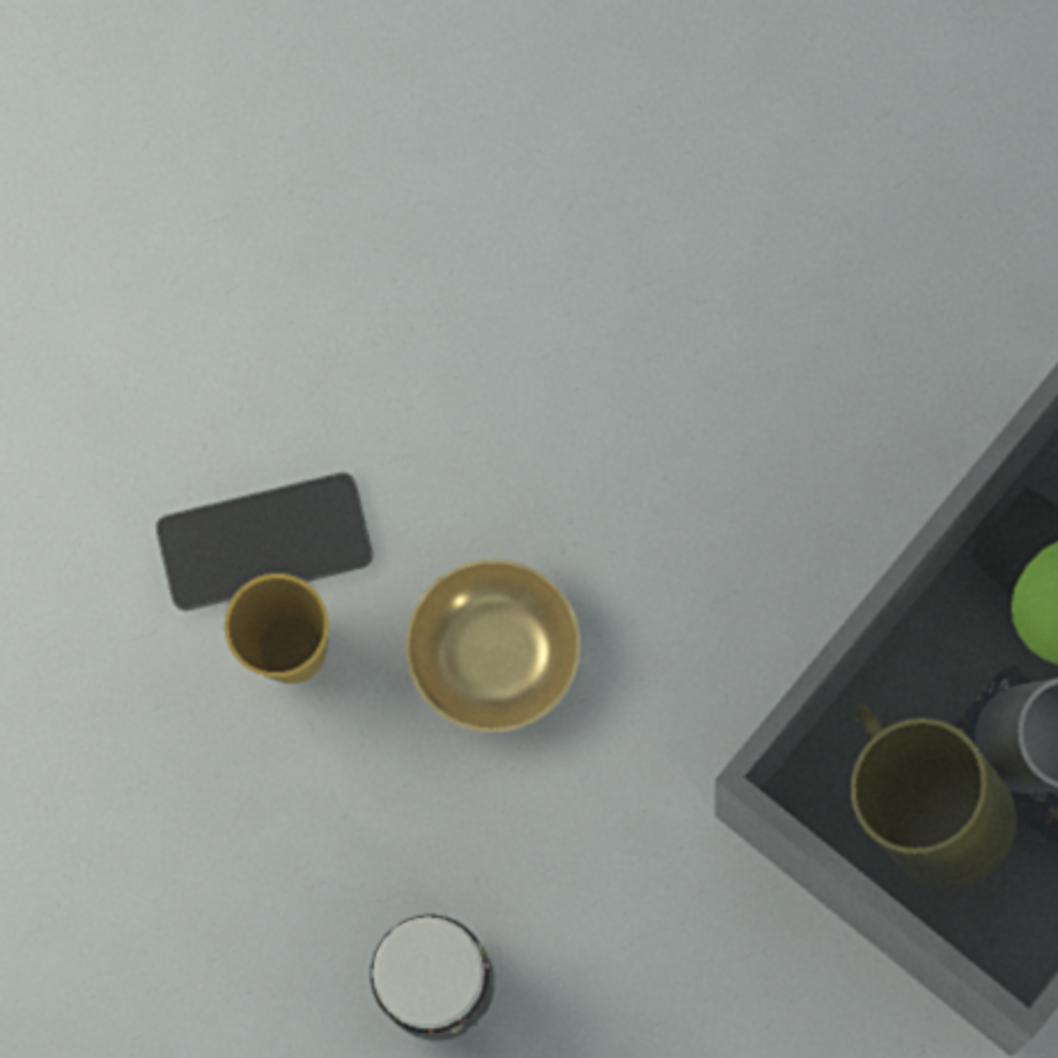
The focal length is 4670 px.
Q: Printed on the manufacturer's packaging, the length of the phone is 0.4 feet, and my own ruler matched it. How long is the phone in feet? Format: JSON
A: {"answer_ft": 0.4}
